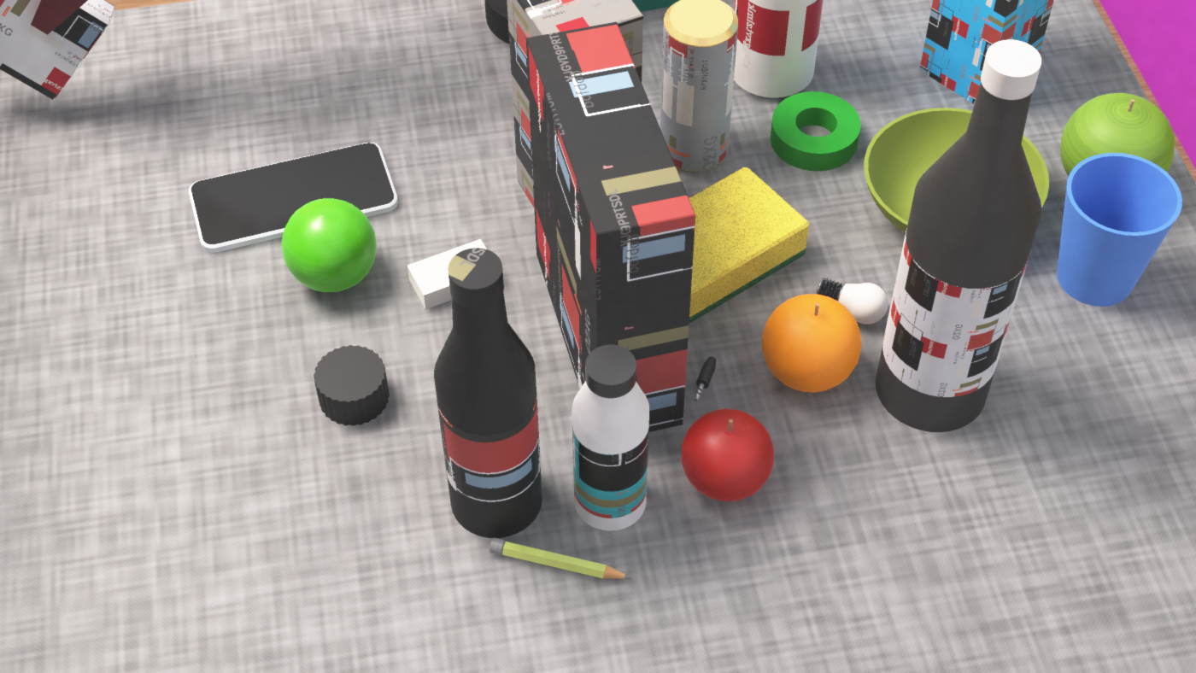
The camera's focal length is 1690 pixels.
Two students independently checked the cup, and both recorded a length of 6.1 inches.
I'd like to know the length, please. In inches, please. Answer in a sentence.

The overall length of the cup works out to 6.1 inches.

